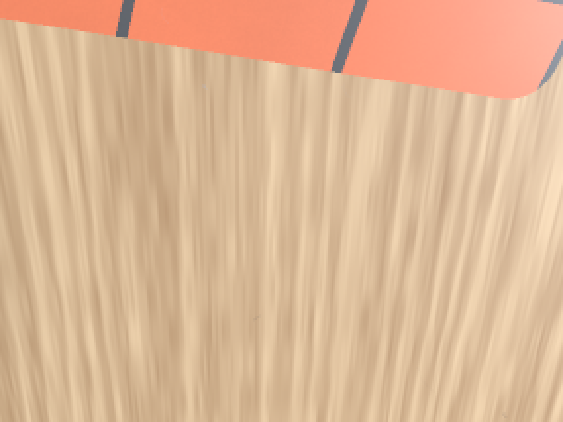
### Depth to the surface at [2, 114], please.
Approx. 9.9 inches

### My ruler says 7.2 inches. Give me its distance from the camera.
7.2 inches

